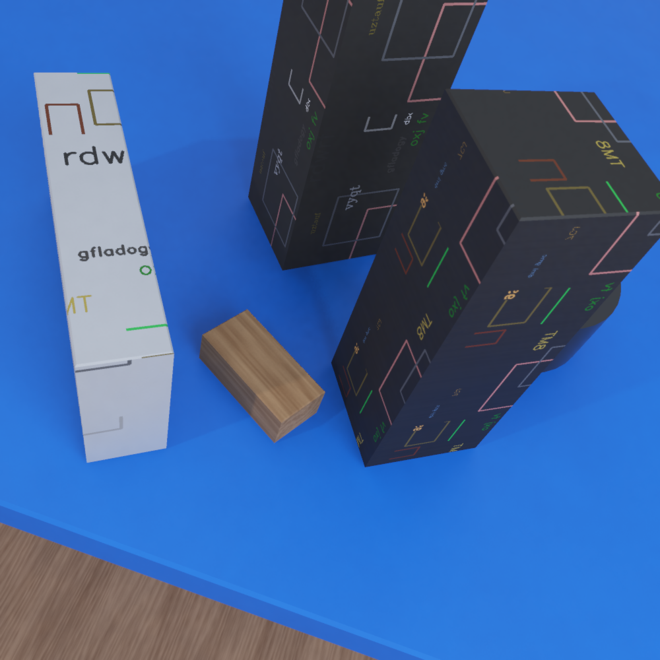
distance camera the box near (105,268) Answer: 29.8 centimeters
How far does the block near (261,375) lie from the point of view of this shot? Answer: 36.1 centimeters
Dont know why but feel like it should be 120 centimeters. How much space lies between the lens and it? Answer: 36.1 centimeters
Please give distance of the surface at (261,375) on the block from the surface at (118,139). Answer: 13.9 centimeters
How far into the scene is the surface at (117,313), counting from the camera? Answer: 28.6 centimeters
